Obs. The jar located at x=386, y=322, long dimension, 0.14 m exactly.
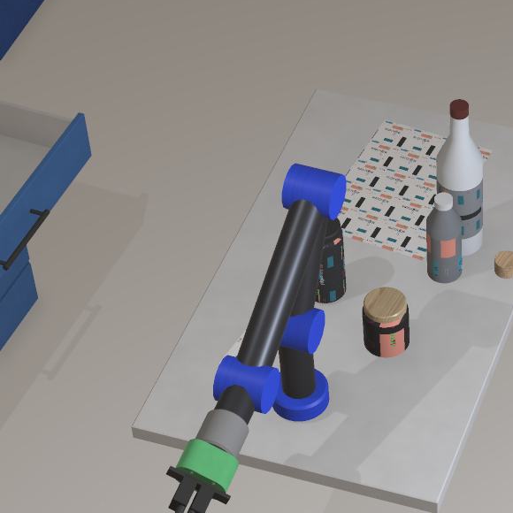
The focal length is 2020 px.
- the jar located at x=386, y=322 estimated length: 0.14 m
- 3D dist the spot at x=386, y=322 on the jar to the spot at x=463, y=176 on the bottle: 0.35 m
